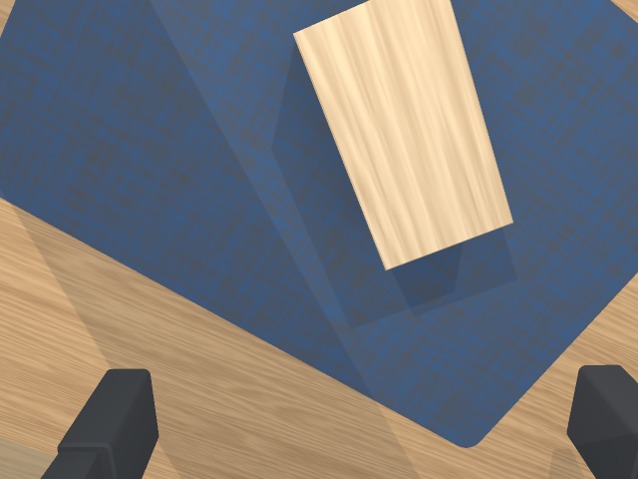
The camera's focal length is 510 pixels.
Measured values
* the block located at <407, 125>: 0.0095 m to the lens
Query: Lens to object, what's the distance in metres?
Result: About 0.196 m, going by the photo. Is 0.0095 m a typo?
